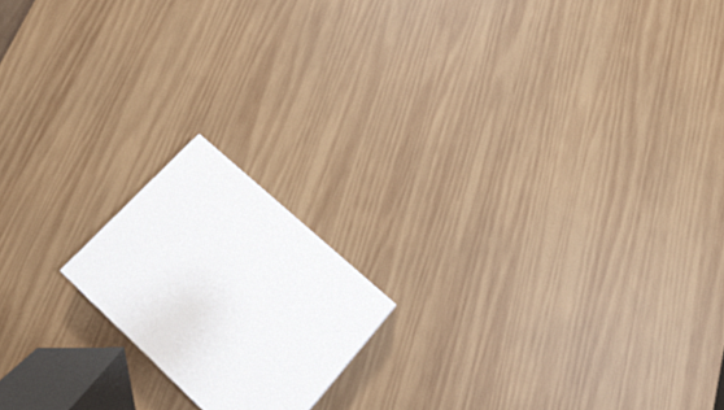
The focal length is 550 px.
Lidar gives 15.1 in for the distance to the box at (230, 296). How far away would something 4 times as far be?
Going by the figure you gave, it's 60.4 in.
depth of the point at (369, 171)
The depth is 16.7 in.
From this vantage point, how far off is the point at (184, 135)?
17.4 in.
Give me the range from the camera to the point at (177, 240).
The camera is 15.5 in from the point at (177, 240).
